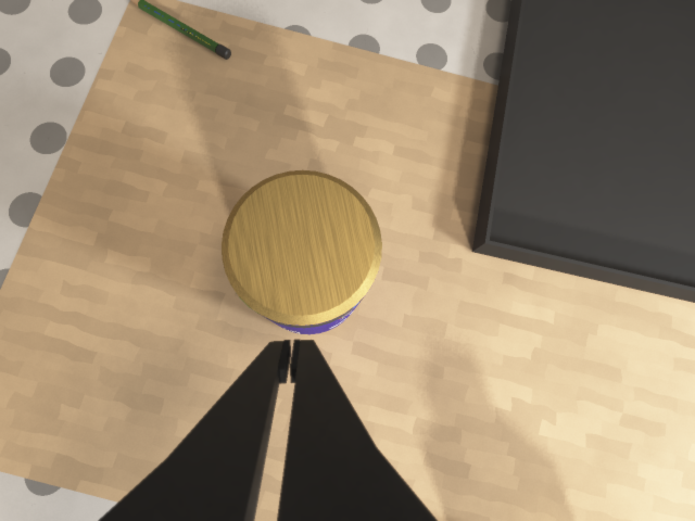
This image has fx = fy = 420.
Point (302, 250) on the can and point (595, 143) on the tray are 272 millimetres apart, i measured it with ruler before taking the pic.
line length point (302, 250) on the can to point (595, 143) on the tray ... 272 millimetres
